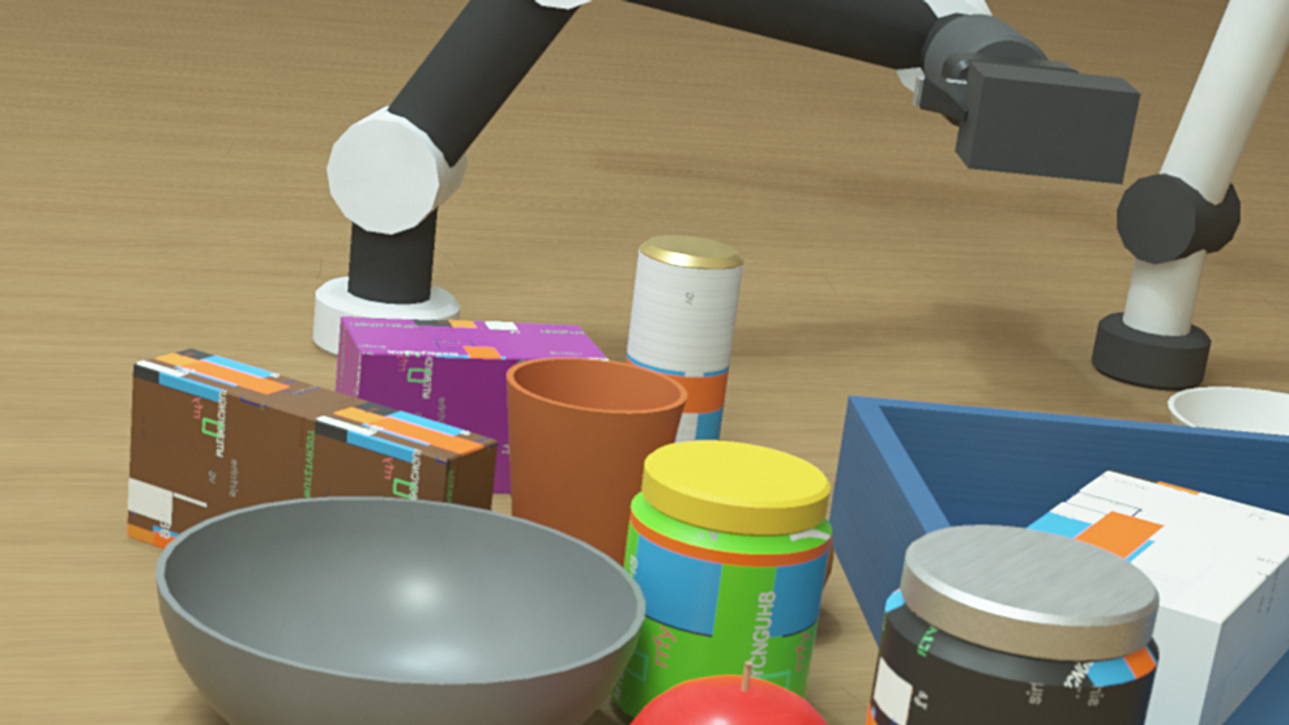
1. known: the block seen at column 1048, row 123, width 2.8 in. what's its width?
2.8 in
